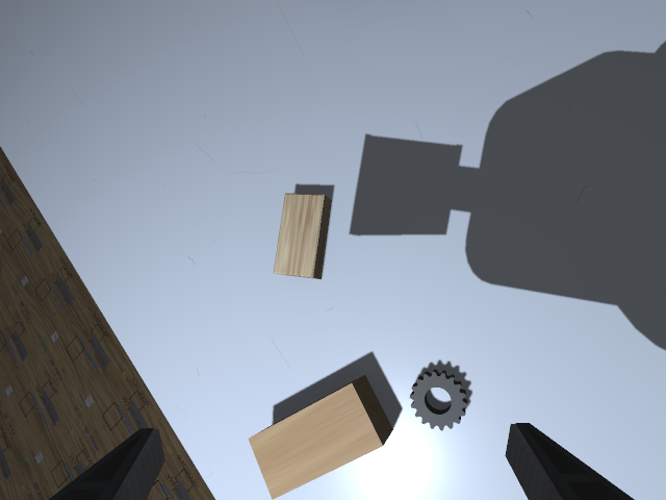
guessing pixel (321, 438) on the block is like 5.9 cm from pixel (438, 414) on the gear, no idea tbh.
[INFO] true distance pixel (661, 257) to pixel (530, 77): 11.7 cm
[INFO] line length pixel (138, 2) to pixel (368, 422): 39 cm
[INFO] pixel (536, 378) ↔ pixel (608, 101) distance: 15 cm
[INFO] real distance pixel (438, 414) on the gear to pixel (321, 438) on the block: 6.2 cm
